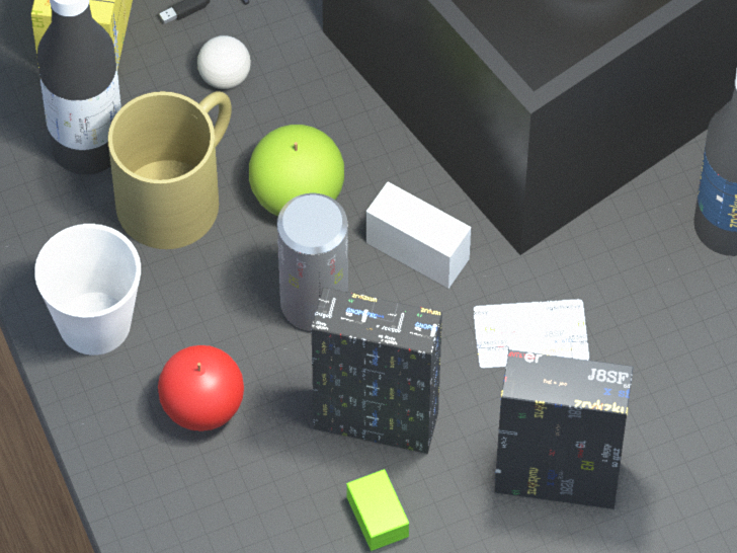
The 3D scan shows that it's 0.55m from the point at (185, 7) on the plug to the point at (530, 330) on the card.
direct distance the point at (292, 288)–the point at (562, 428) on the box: 0.35m
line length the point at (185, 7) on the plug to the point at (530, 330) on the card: 0.55m
